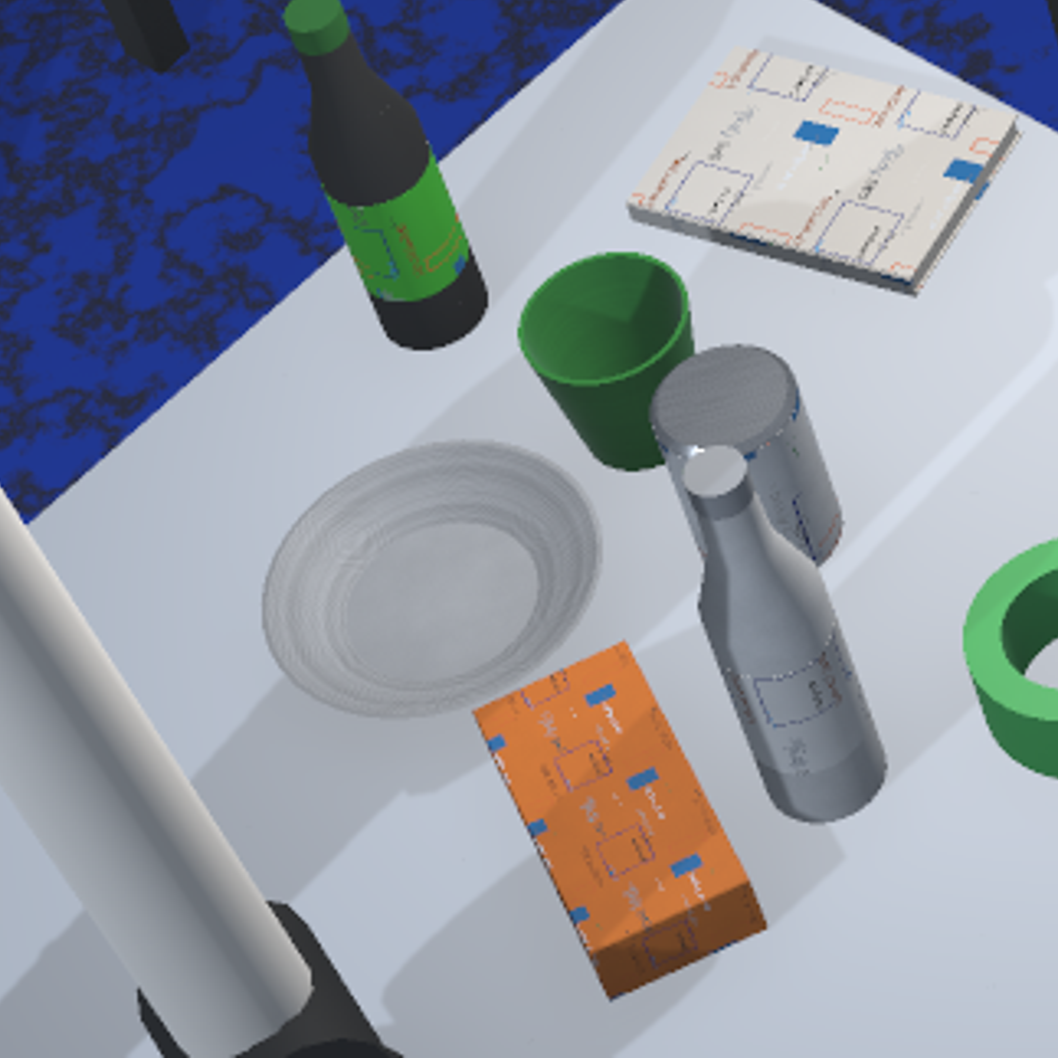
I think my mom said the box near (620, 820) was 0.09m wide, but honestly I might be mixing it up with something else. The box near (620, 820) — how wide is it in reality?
Somewhere near 0.08m.
